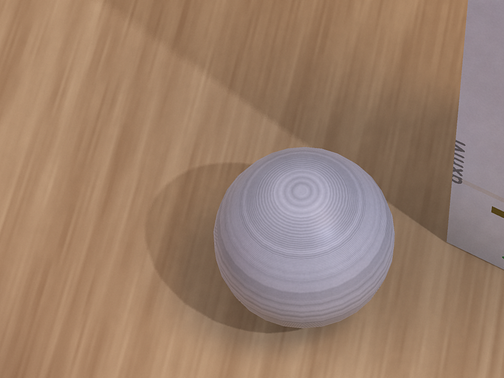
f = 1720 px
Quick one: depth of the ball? 51 cm
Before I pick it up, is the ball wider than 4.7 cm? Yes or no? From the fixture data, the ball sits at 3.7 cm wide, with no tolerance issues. no
